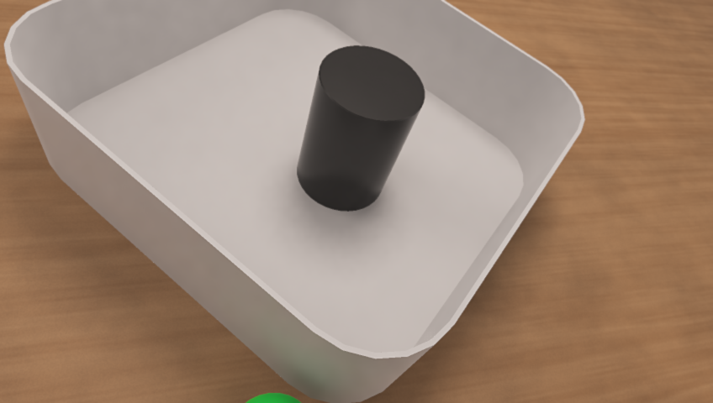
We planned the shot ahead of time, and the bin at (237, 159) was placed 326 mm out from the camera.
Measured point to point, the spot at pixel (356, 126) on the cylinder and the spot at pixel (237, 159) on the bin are 105 mm apart.
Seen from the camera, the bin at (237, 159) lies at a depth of 326 mm.
